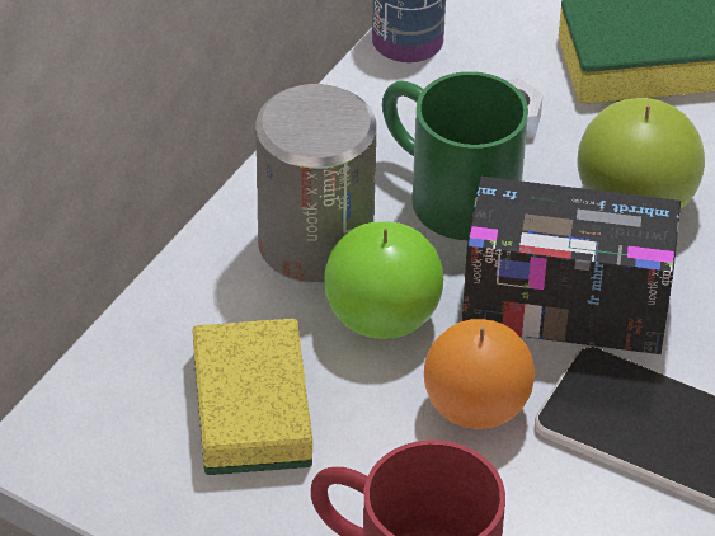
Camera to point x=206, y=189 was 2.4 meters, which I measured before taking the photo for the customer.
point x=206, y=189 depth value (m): 2.4
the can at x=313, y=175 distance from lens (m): 1.7
